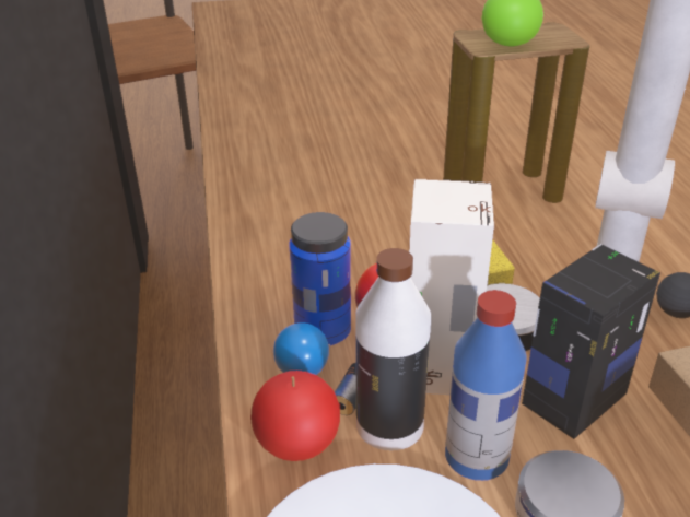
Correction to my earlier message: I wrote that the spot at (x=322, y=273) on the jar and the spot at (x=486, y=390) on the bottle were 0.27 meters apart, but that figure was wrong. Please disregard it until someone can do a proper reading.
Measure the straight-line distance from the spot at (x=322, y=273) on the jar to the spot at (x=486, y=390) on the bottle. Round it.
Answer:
0.22 meters
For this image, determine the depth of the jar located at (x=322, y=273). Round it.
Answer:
0.77 meters
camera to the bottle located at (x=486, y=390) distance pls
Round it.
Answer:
0.62 meters
